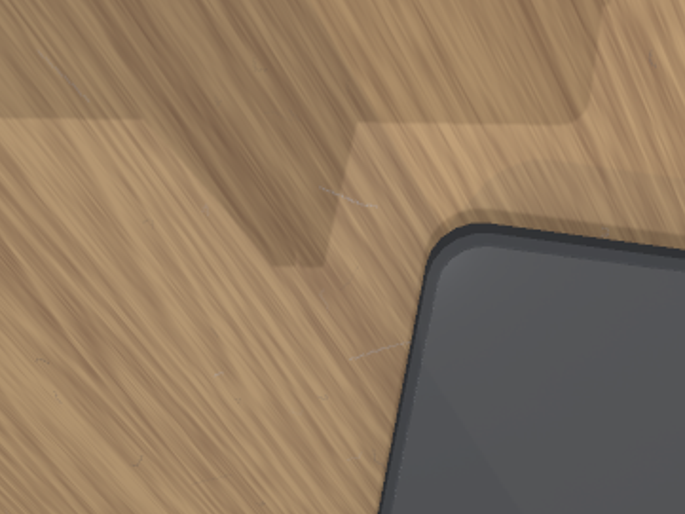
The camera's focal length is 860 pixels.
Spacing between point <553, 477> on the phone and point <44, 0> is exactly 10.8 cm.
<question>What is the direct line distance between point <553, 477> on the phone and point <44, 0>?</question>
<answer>10.8 cm</answer>
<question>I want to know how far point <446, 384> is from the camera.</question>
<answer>about 13.7 cm</answer>
